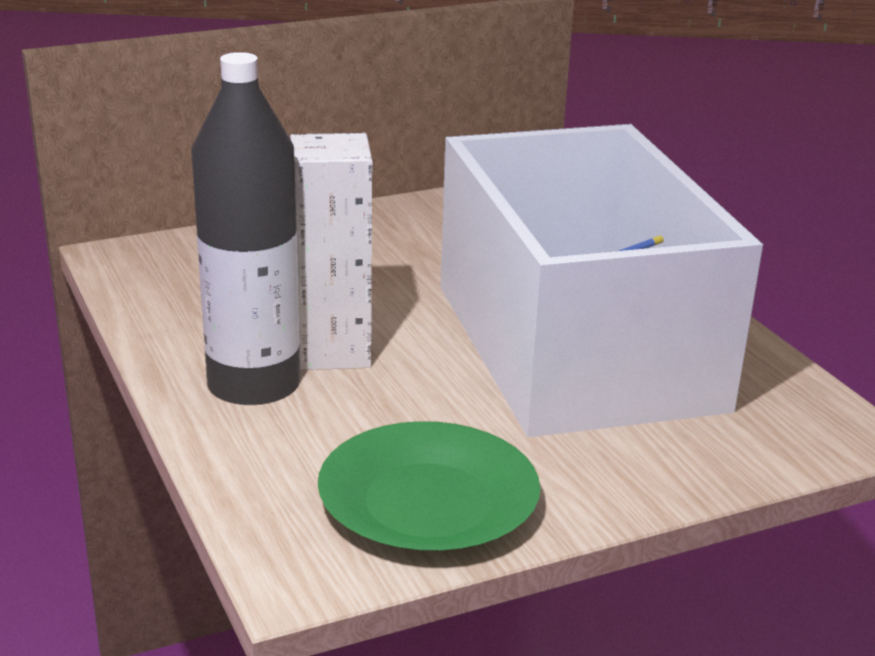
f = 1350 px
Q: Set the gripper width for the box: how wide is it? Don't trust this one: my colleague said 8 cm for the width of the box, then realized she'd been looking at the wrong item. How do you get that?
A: Distance: about 123.0 cm
Edge pixels: (297, 252), (371, 249)
Size in pixels = sqrt((371 - 297)^2 + (252 - 249)^2) = 74 px
Real size = distance * size in pixels / focal length = 123.0 * 74 / 1350 = 6.7 cm
